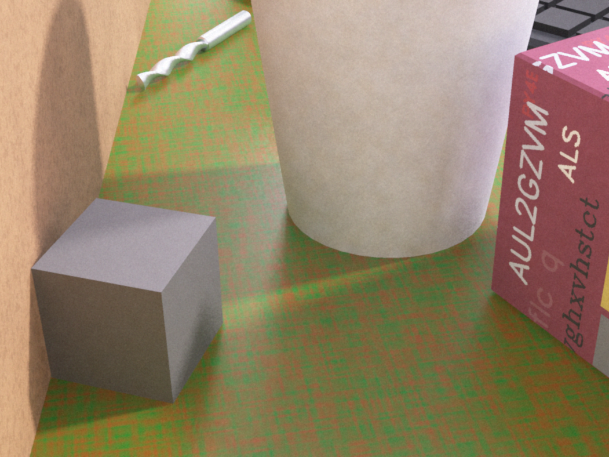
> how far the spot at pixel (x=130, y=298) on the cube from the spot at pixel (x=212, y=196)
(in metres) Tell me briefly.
Around 0.093m, point to point.
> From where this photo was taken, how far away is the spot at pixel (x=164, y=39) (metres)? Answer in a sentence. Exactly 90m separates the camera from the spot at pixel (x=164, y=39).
About 0.412m, going by the photo. Is 90m a typo?
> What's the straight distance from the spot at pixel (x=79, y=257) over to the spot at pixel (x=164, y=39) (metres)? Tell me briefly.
About 0.2m.
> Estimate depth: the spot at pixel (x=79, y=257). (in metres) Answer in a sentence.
The camera is 0.23m from the spot at pixel (x=79, y=257).
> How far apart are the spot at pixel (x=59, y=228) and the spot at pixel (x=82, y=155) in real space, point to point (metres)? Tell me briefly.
Straight line: 0.038m.
